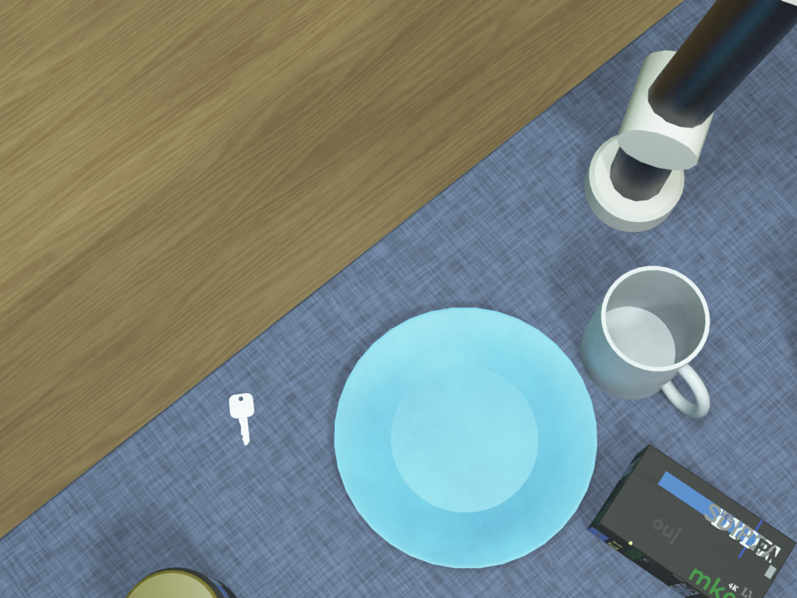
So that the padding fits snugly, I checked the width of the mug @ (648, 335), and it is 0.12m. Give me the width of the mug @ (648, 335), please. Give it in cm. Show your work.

Real size ~ 12.0 cm, as given
There's nothing to calculate: the width is 12.0 cm.
